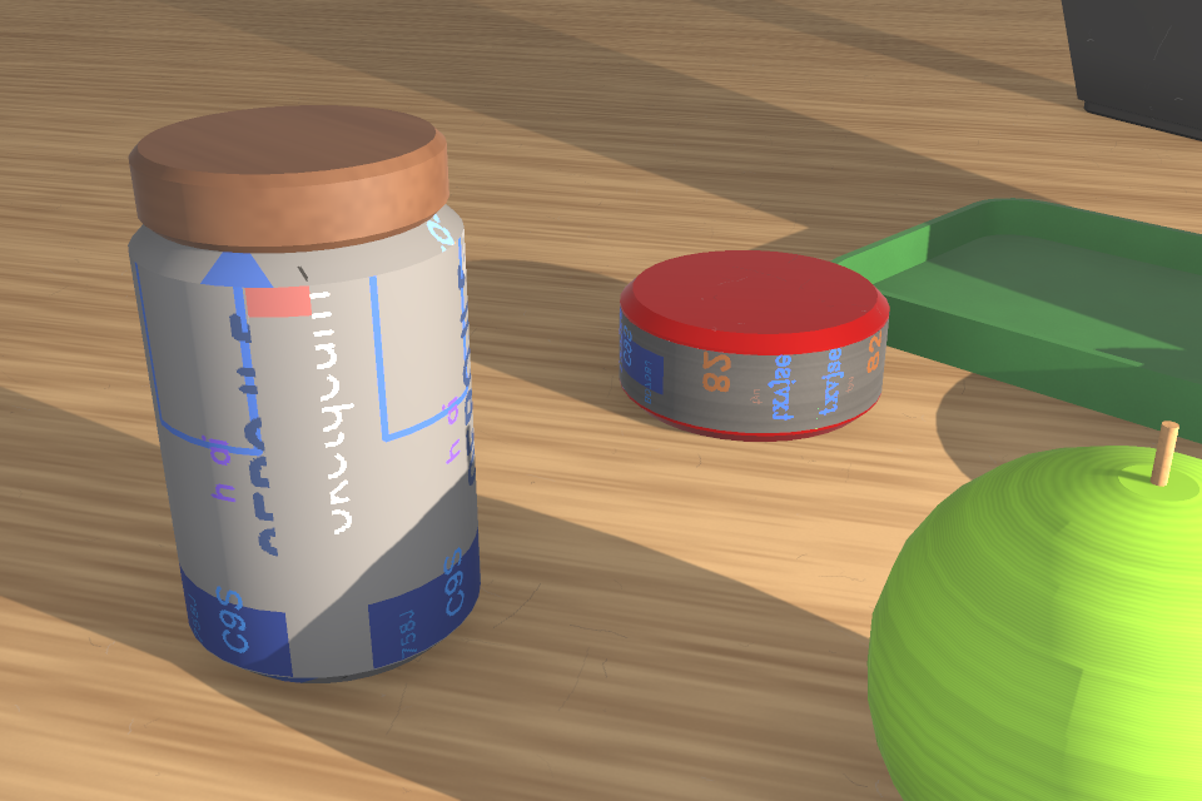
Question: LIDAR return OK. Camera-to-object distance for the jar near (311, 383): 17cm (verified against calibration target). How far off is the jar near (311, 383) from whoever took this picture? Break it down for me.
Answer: Depth ≈ 17.0 cm, as given
So the depth is 17.0 cm.
